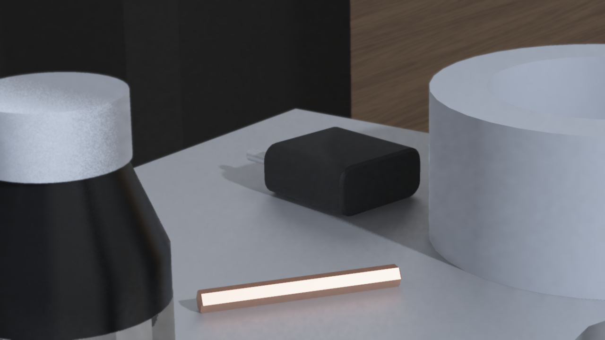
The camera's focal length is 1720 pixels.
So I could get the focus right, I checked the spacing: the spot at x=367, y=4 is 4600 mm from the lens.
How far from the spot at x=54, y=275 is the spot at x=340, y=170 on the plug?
~254 mm.
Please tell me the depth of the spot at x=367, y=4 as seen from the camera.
4600 mm.
